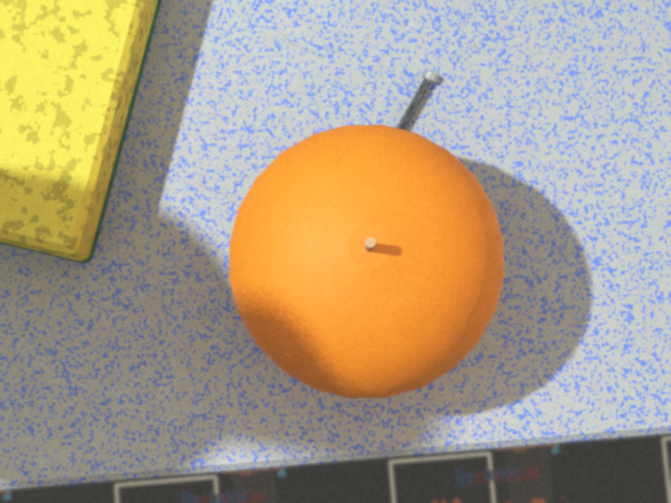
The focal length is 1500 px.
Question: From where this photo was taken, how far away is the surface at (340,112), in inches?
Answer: 17.6

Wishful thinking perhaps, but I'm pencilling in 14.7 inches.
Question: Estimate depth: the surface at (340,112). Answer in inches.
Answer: 17.6

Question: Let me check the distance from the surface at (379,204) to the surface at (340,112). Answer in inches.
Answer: 3.1

